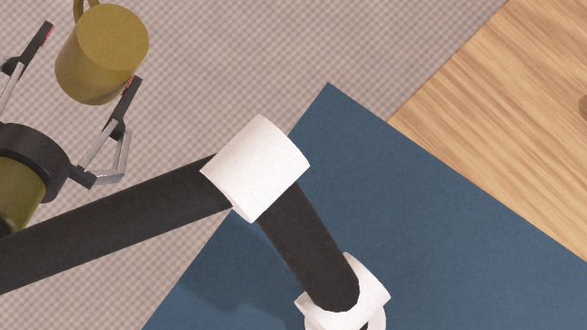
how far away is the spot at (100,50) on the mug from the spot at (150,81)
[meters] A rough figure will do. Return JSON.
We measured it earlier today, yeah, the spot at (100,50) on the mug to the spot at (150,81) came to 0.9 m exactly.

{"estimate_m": 0.9}

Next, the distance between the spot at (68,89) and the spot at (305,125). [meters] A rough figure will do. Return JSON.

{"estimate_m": 0.3}

